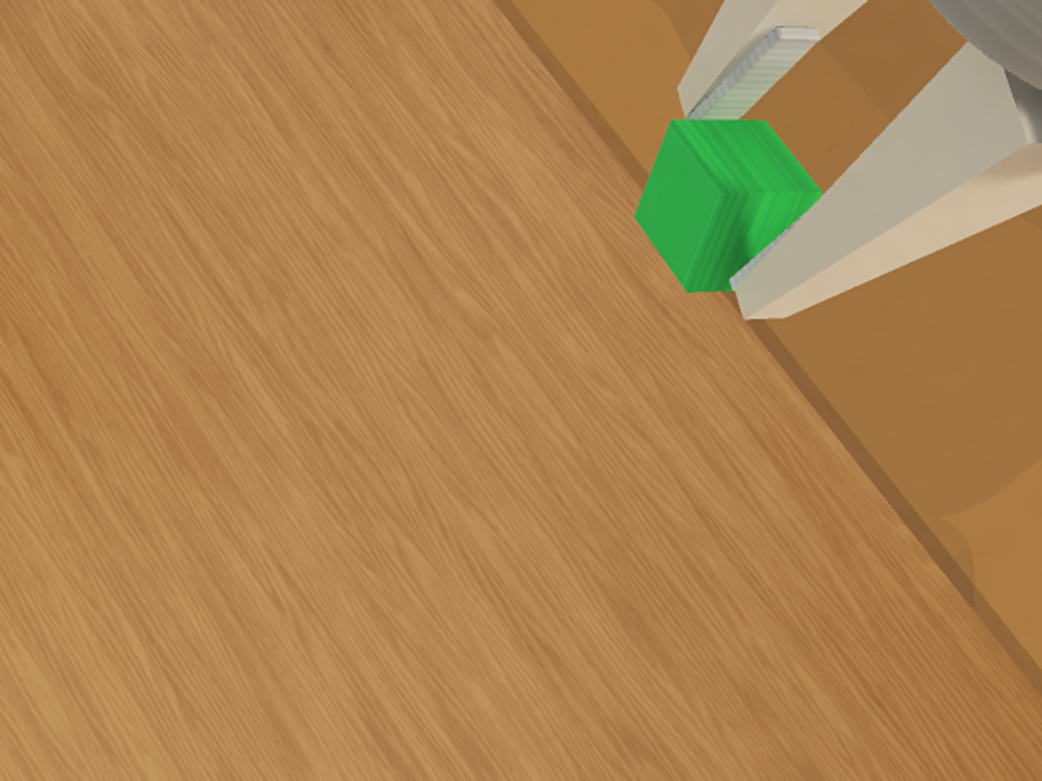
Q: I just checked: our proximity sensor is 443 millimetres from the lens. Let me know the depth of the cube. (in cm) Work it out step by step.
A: Real size ≈ 3.1 cm
Edges: (658, 251), (773, 130)
Size in the image = √((773 − 658)² + (251 − 130)²) = 167 px
Focal length ≈ 2420 px
Distance from the camera = focal length × real size / size in the image = 2420 × 3.1 / 167 = 44.9 cm
